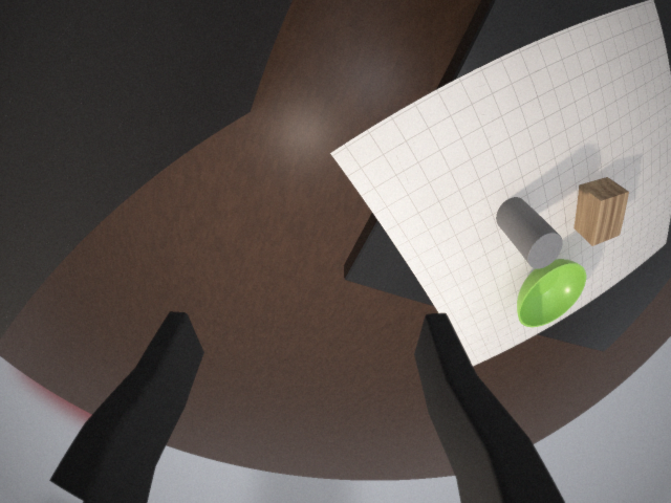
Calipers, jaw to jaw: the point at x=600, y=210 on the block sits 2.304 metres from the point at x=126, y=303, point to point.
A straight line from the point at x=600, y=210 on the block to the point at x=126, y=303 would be 2.304 metres long.
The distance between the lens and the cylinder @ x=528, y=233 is 0.285 metres.
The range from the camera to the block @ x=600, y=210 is 0.286 metres.
